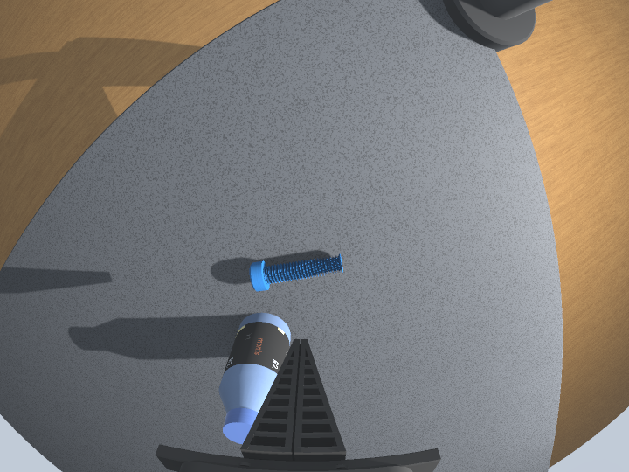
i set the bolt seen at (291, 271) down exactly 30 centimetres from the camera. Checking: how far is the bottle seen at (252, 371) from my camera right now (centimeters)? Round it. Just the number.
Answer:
25
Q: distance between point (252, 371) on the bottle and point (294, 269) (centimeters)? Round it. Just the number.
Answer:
11
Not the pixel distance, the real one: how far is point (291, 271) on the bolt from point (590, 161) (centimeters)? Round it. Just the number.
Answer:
205
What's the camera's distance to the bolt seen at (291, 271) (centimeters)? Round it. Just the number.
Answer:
30
